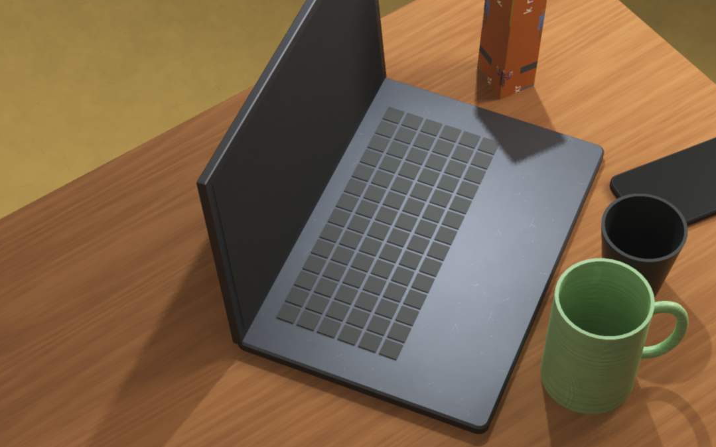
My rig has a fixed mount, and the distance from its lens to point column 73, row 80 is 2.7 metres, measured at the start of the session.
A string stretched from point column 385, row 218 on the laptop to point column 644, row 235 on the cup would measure 0.2 metres.
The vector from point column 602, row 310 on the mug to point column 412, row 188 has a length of 0.2 metres.
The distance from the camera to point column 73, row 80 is 2.7 metres.
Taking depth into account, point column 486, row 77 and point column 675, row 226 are 0.3 metres apart.
